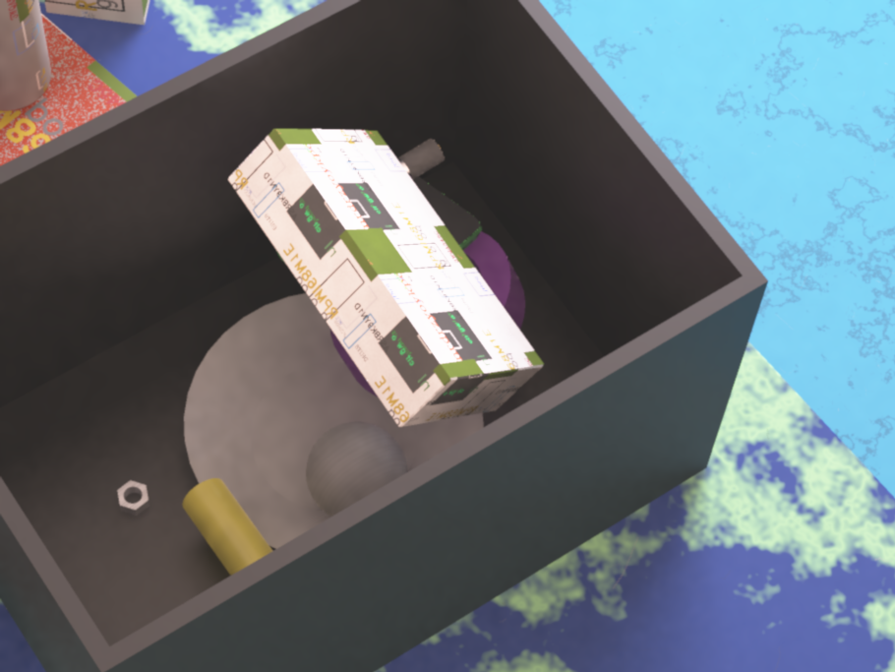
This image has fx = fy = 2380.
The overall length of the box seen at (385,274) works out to 0.18 m.
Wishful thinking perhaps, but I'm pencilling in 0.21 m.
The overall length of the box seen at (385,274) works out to 0.18 m.
